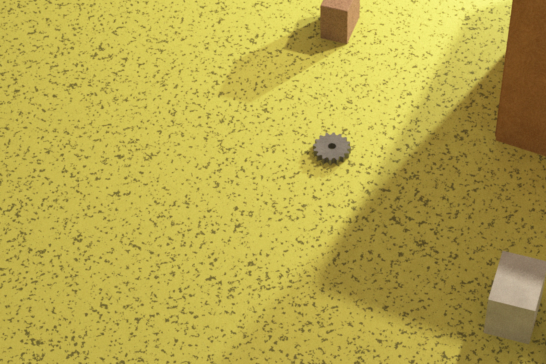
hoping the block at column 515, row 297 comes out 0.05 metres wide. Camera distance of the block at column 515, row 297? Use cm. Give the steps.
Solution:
Physical size ≈ 5.9 cm
Edge pixels: (490, 291), (540, 303)
Size in pixels = sqrt((540 - 490)^2 + (303 - 291)^2) = 51 px
Focal length ≈ 1410 px
Distance from the camera = focal length * physical size / size in pixels = 1410 * 5.9 / 51 = 163.1 cm
